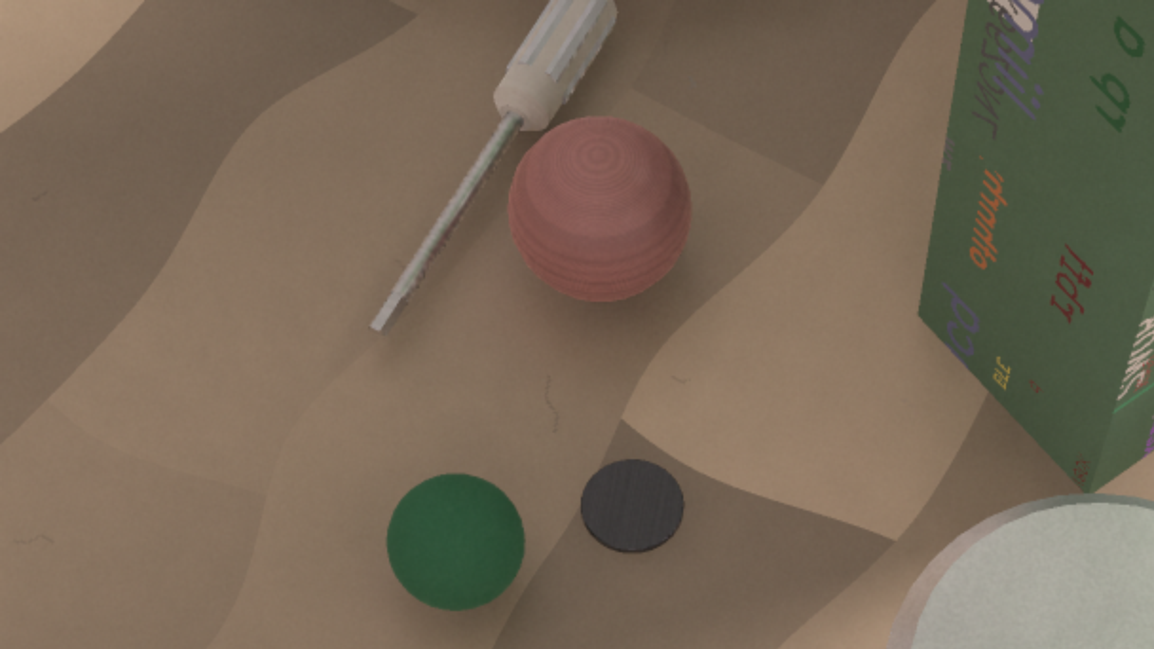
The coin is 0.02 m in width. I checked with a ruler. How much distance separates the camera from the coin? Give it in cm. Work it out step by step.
Physical size = 2.0 cm (your figure)
Opposite edges: (581, 506), (682, 506)
Size in pixels = 682 − 581 = 101 px
Focal length ≈ 2620 px
Distance from the camera = focal length × physical size ÷ size in pixels = 2620 × 2.0 ÷ 101 = 51.9 cm
